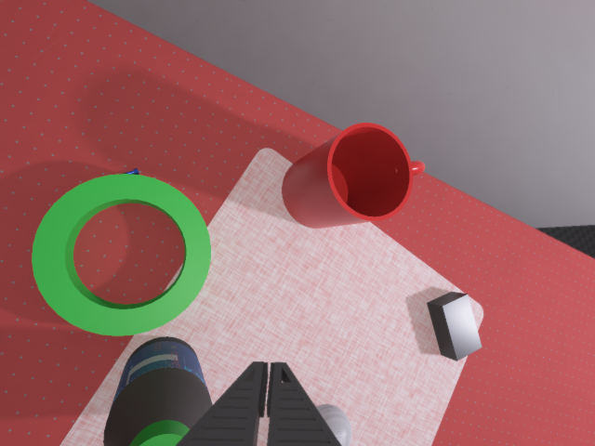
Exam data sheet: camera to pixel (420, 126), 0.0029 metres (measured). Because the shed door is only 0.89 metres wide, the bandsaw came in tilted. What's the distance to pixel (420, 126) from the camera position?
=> I think there's been a mix-up: it looks like 0.75 metres, not 0.0029 metres.
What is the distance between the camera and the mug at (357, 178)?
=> Maybe 0.311 metres.
